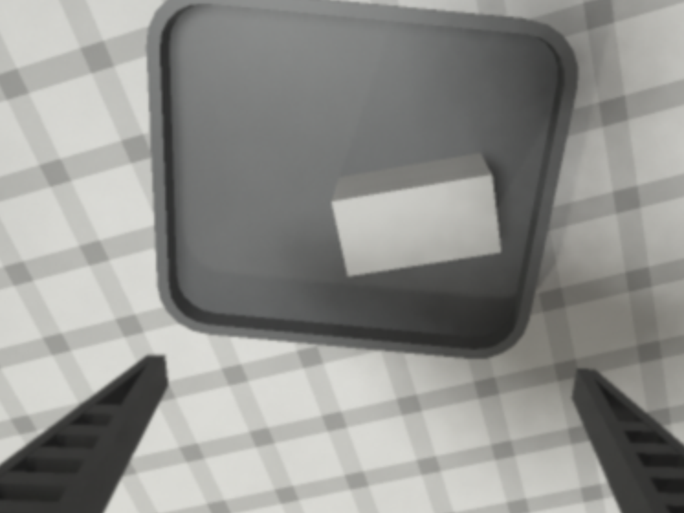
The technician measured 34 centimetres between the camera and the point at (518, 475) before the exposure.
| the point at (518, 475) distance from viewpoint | 34 centimetres. |
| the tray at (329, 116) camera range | 27 centimetres. |
